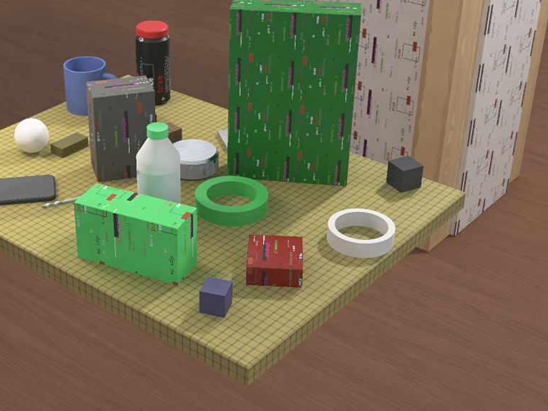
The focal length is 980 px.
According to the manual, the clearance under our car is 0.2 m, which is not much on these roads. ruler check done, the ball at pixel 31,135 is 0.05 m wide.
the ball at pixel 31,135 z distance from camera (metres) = 1.47
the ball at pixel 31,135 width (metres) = 0.05
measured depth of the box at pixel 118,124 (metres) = 1.39
